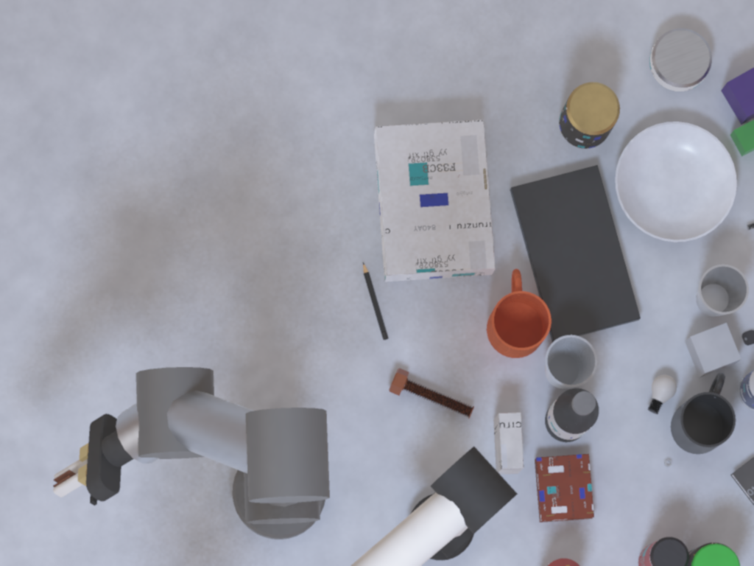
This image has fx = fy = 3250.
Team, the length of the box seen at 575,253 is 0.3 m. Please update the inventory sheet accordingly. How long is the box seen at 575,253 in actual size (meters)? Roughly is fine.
0.3 m
